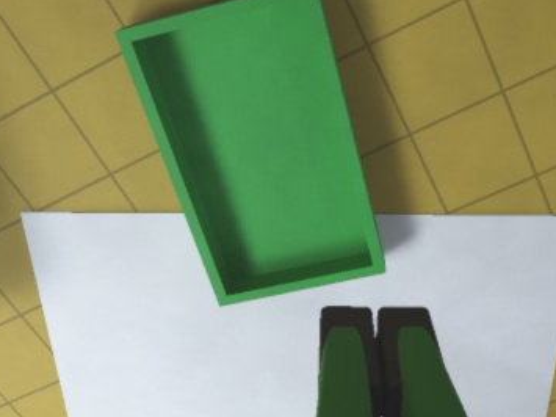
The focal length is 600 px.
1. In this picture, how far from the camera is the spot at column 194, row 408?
I'd estimate 45.6cm.
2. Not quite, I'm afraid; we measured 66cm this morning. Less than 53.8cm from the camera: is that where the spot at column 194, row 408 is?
no
